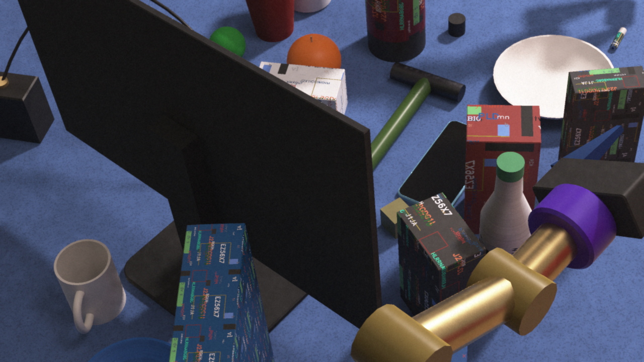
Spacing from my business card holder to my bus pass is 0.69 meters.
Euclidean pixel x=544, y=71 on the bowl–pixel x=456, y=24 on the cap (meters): 0.15
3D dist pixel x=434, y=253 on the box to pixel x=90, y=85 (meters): 0.45
